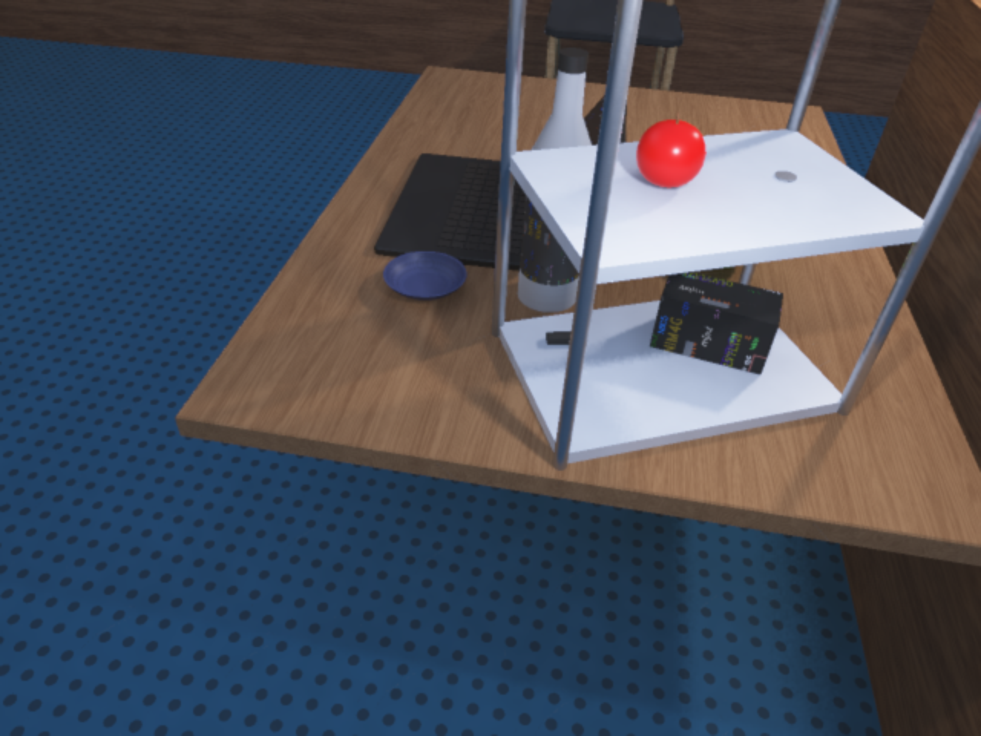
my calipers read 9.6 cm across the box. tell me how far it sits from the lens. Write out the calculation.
Real size = 9.6 cm, as given
Edge pixels: (660, 306), (774, 334)
Size in the image = √((774 - 660)² + (334 - 306)²) = 117 px
Focal length ≈ 750 px
Depth = focal length · real size / size in the image = 750 · 9.6 / 117 = 61.5 cm
